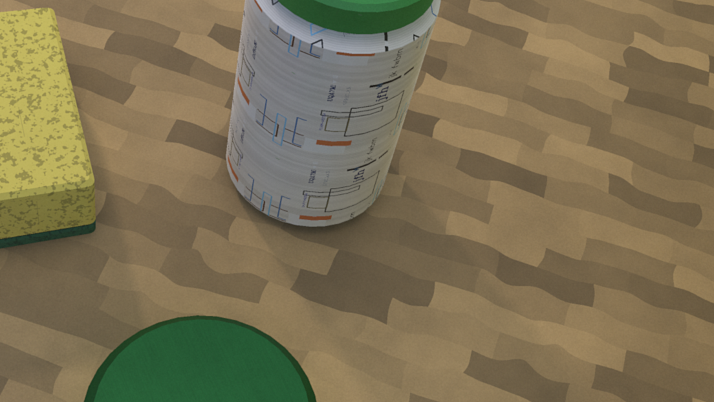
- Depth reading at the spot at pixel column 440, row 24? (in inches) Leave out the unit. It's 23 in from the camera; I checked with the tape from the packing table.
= 23
